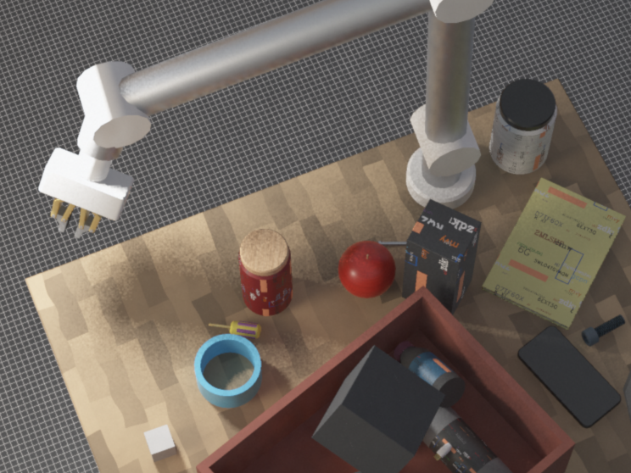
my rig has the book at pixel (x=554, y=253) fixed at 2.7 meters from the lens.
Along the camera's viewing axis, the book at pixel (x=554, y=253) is 2.7 meters out.
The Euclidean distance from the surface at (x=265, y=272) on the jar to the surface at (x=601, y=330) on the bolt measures 0.5 meters.
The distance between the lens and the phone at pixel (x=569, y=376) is 2.6 meters.
